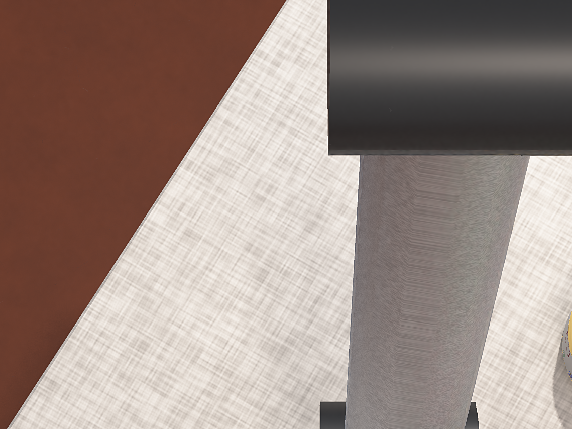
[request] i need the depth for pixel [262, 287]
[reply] About 110.1 cm.
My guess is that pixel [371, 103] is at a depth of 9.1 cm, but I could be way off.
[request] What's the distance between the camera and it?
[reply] About 53.3 cm.
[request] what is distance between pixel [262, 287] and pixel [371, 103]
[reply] About 57.4 cm.
